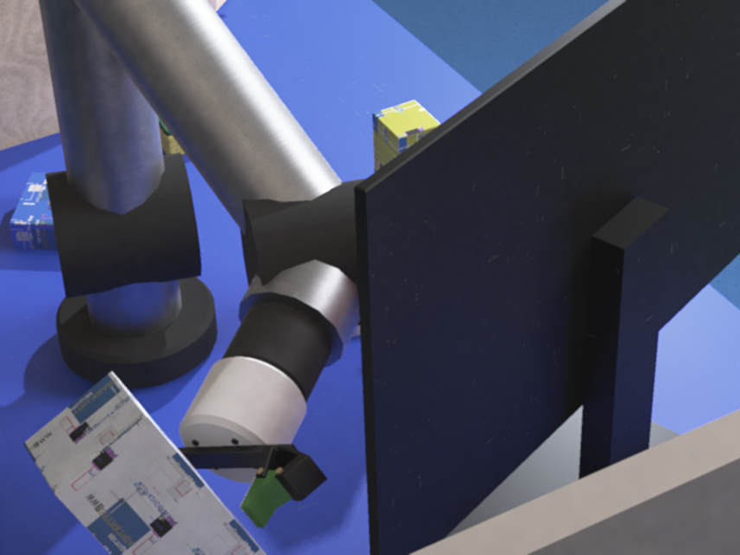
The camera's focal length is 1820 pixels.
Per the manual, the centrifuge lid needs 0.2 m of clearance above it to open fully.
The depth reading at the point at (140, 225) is 1.43 m.
